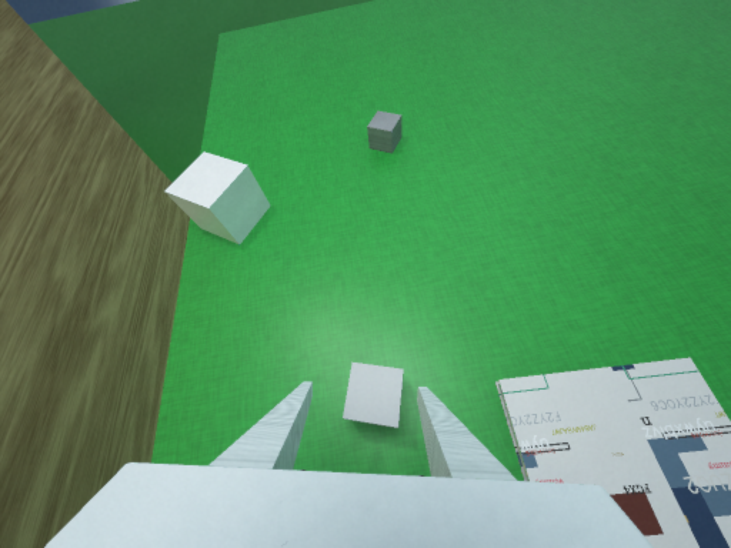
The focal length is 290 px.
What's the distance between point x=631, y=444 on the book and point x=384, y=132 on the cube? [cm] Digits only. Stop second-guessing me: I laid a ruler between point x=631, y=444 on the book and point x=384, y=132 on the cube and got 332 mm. 33.2
